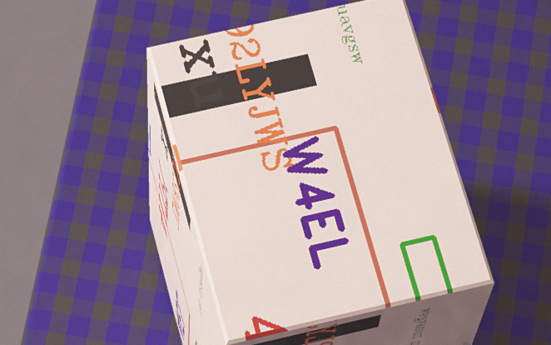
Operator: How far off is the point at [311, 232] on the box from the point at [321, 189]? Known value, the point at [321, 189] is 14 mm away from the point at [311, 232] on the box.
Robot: The segment joining the point at [311, 232] on the box and the point at [321, 189] has a length of 14 mm.
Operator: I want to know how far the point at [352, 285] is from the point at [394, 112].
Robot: Measured in 3D, the distance from the point at [352, 285] to the point at [394, 112] is 58 mm.
